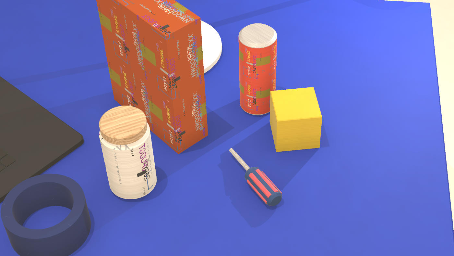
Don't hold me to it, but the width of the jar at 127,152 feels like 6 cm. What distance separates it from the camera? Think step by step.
True size: about 6.2 cm
Edge pixels: (103, 155), (152, 148)
Apparent size = sqrt((152 - 103)^2 + (155 - 148)^2) = 49 px
Focal length: about 760 px
Distance from the camera = focal length * true size / apparent size = 760 * 6.2 / 49 = 96.2 cm
